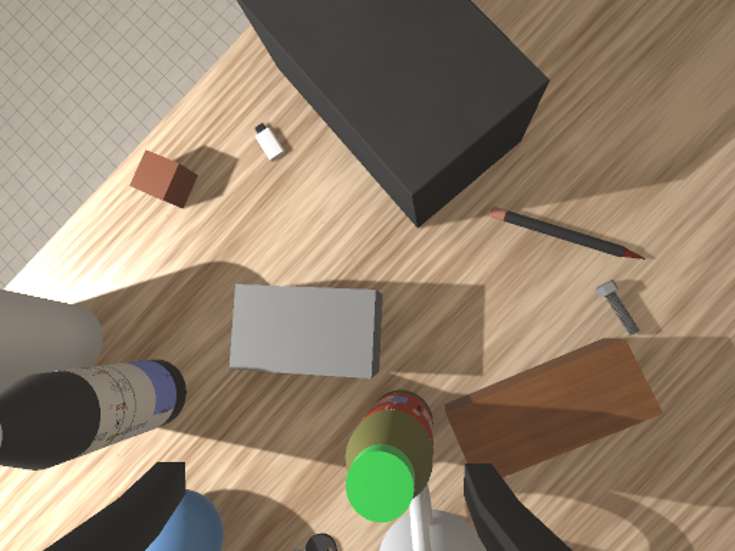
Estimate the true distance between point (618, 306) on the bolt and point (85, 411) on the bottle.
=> 0.338 m
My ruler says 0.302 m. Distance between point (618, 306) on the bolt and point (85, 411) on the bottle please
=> 0.302 m
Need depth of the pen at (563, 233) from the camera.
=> 0.307 m
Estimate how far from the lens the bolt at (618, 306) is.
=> 0.298 m
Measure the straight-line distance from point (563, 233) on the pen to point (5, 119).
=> 1.514 m
